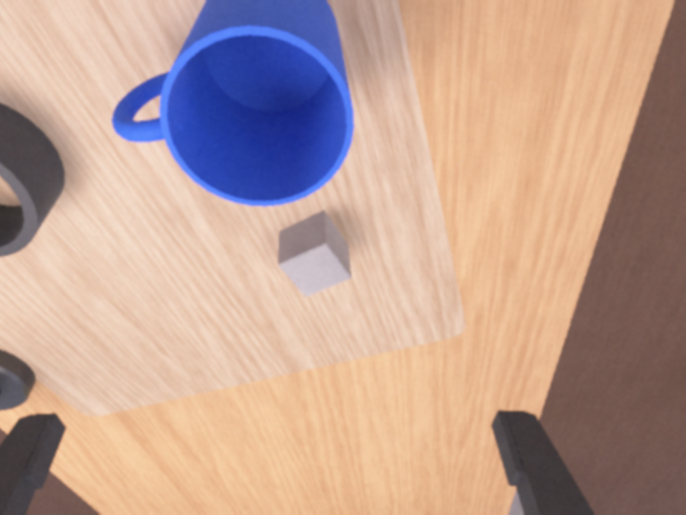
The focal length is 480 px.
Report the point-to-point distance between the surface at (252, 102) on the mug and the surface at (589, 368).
Approximately 1.963 metres.
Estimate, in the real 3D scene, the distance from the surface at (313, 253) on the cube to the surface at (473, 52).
Approximately 0.159 metres.
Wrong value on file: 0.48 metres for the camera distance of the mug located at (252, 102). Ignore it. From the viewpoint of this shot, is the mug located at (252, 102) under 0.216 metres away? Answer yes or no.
No.
